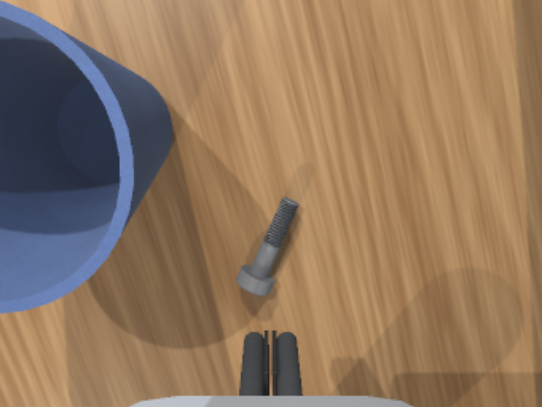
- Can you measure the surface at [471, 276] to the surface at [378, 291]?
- 1.6 inches.
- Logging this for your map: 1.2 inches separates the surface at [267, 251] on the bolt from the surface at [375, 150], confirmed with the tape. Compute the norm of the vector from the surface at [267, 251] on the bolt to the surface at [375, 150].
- 1.2 inches.
